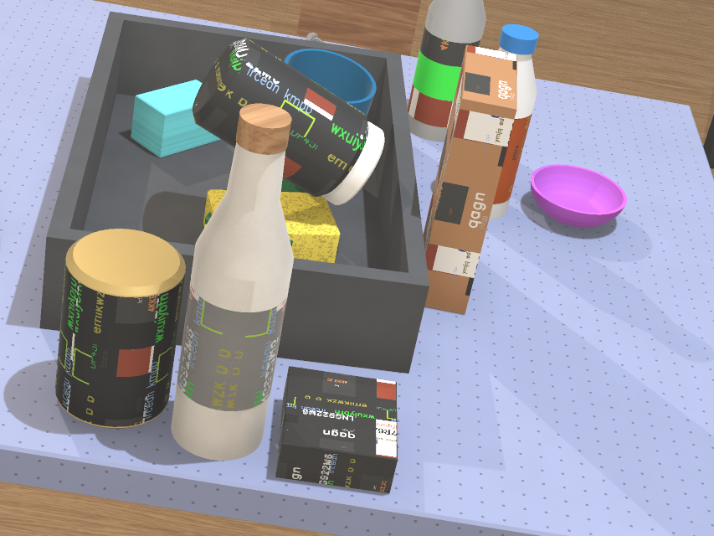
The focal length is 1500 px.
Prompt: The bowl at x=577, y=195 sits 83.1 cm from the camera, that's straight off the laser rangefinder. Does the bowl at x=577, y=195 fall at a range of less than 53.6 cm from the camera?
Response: no

